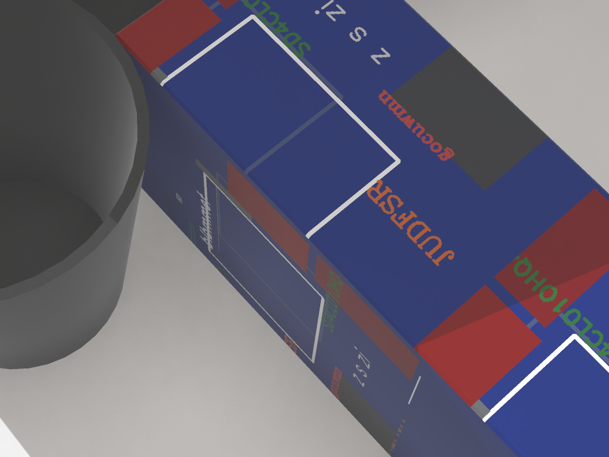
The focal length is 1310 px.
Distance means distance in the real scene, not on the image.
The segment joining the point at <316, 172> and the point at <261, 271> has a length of 0.055m.
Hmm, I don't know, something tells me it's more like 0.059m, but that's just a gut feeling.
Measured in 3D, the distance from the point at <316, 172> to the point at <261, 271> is 0.055m.
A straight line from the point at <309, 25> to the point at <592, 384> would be 0.117m long.
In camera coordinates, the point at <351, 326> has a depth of 0.336m.
